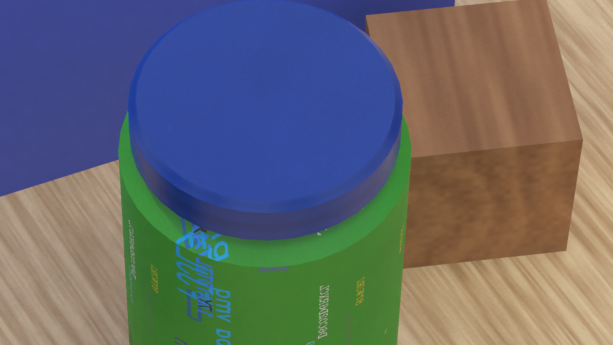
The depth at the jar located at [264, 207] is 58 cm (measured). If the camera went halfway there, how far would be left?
29 cm.
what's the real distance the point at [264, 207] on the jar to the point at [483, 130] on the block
About 12.9 cm.
